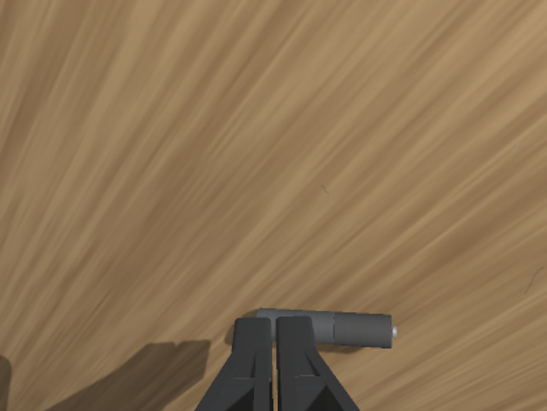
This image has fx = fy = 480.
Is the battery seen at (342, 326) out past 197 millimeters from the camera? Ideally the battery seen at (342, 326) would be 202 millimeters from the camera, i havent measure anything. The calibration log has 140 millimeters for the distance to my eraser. no
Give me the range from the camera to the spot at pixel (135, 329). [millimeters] about 189 millimeters
